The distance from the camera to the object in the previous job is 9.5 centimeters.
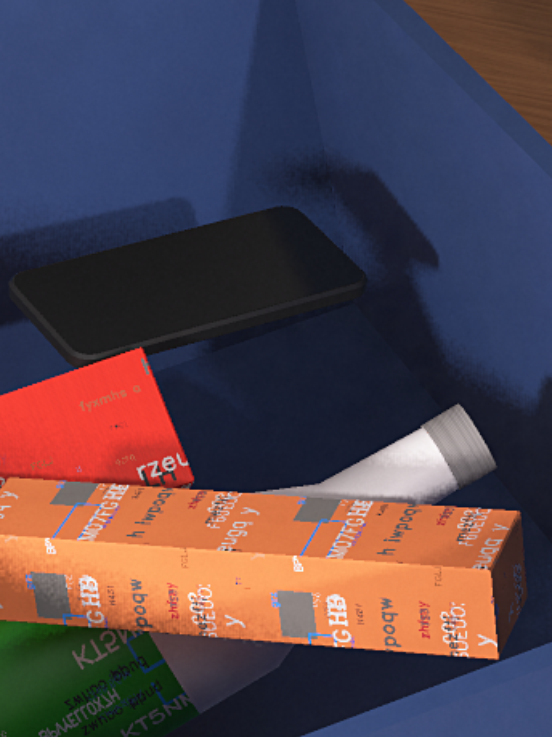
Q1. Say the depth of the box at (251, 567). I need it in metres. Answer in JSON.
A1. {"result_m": 1.25}

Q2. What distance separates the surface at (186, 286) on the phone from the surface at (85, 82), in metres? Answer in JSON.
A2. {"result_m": 0.17}

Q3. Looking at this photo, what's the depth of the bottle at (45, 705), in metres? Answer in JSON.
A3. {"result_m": 1.3}

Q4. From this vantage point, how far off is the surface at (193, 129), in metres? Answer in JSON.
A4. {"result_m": 1.6}

